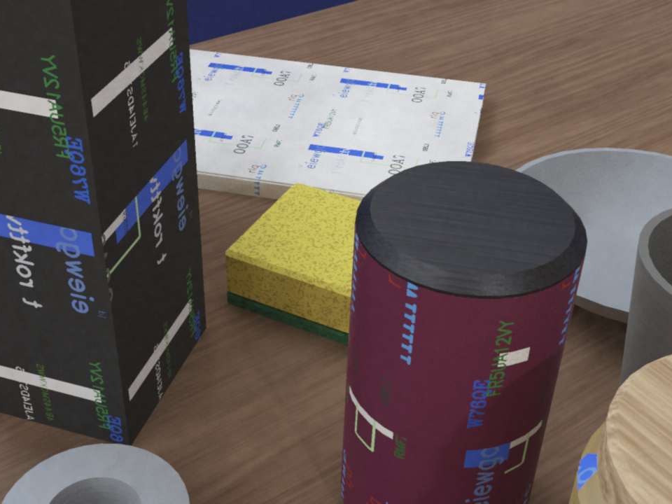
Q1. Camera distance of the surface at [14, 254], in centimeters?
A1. 32 cm

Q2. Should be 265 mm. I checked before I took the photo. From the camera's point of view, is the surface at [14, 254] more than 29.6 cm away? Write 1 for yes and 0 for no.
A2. 0

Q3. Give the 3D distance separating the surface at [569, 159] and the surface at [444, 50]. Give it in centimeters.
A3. 16.1 cm

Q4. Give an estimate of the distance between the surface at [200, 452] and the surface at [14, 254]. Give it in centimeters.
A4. 8.5 cm

